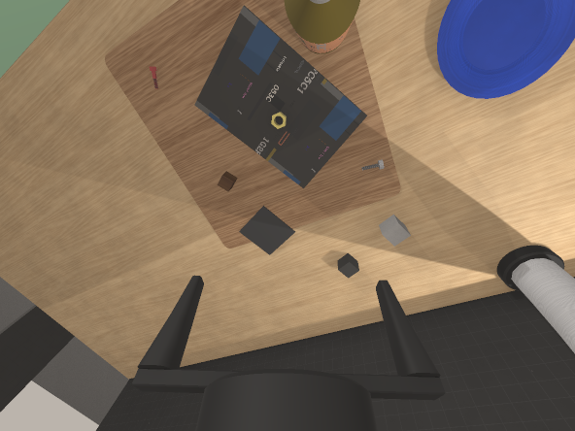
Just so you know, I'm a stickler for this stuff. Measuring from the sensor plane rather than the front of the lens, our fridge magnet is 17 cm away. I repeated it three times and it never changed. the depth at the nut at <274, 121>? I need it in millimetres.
350

